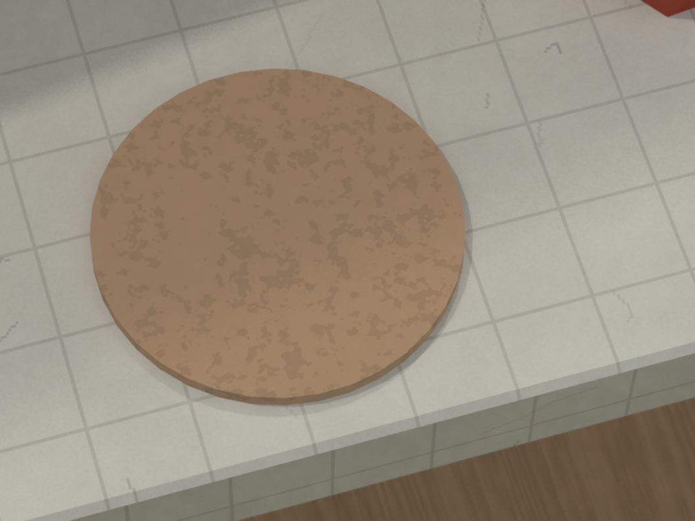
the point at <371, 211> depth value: 0.74 m
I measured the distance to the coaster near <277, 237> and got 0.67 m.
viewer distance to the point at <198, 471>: 0.65 m
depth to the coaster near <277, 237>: 0.67 m
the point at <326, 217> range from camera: 0.67 m
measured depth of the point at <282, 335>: 0.66 m
